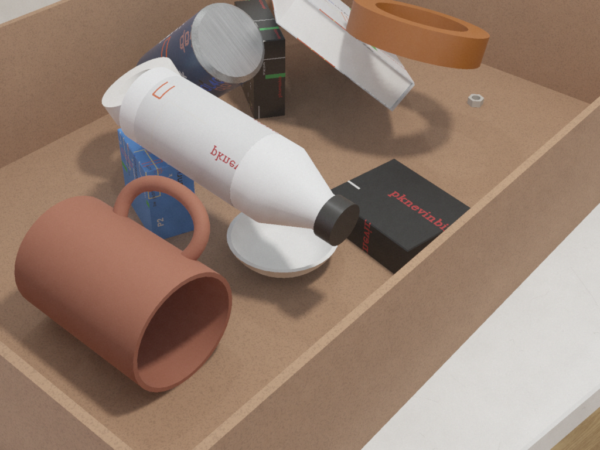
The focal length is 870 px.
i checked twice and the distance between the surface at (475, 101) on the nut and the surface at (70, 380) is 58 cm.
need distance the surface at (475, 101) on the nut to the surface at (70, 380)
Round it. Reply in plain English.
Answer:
It comes to 58 cm.
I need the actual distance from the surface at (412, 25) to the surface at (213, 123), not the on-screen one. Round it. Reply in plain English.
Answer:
It comes to 22 cm.
